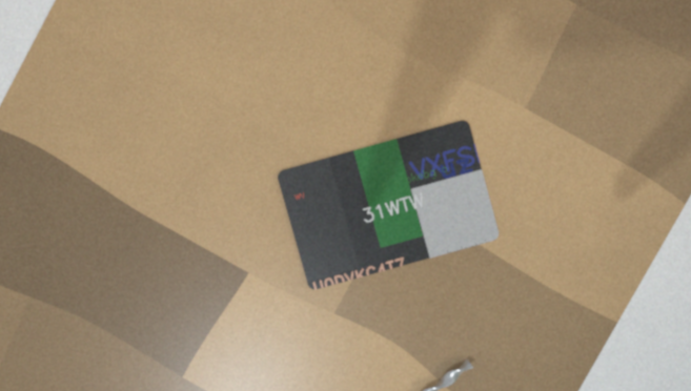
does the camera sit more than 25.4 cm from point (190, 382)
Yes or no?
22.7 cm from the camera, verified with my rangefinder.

No.

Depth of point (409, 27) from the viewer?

21.8 cm.

